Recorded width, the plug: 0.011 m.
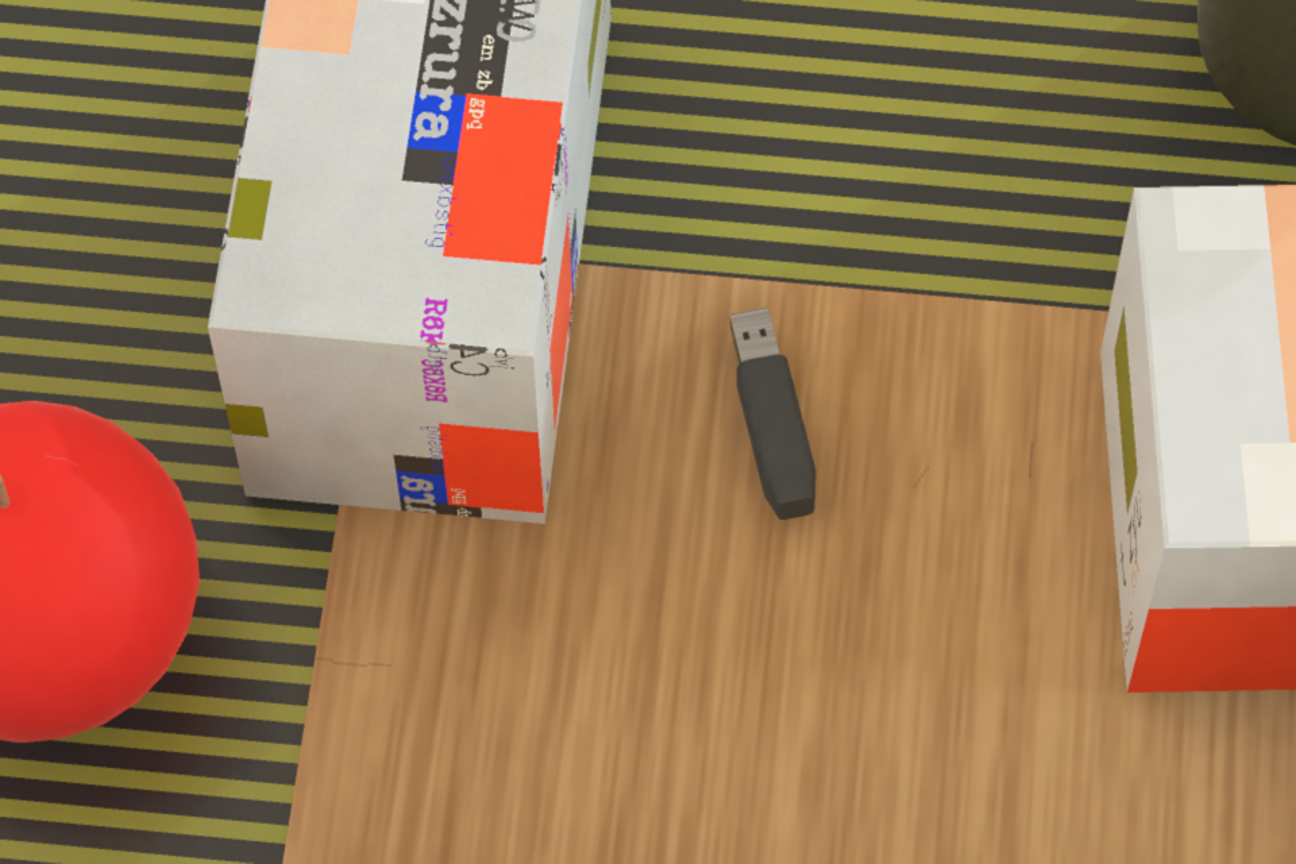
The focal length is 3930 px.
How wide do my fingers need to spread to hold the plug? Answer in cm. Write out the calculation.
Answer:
Actual size = 1.1 cm, as given
There's nothing to calculate: the width is 1.1 cm.
